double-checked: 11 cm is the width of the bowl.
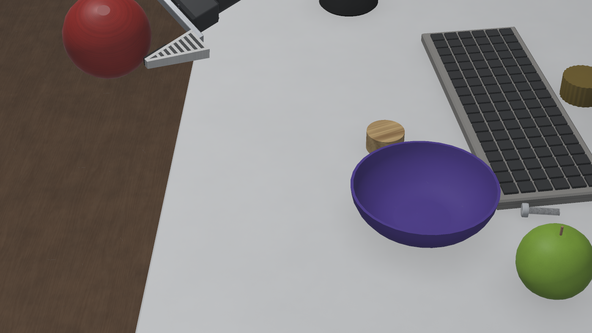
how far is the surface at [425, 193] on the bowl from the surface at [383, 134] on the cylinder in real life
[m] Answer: 0.069 metres
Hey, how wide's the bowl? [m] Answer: 0.11 metres
